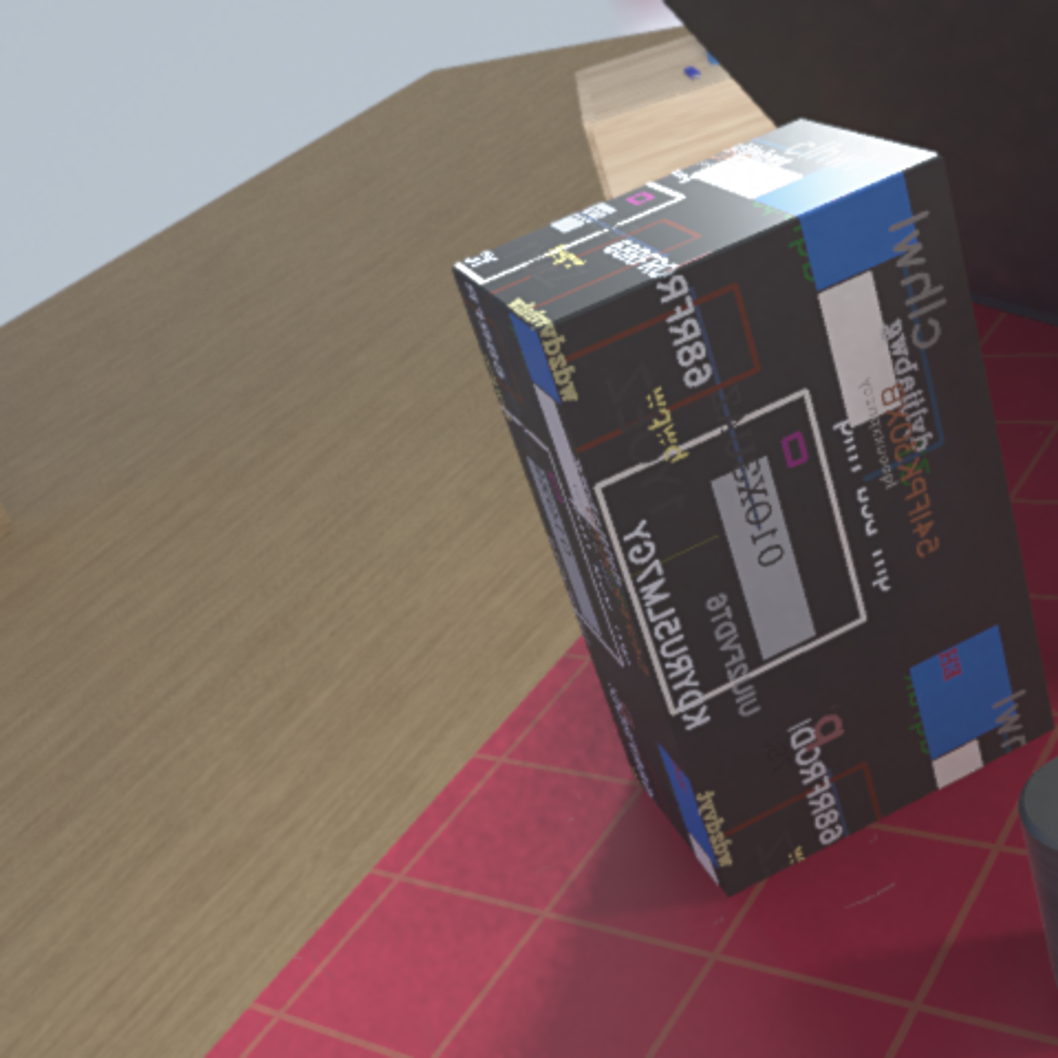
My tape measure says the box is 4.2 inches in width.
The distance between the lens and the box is 13.1 inches.
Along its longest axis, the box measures 6.3 inches.
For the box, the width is 4.2 inches.
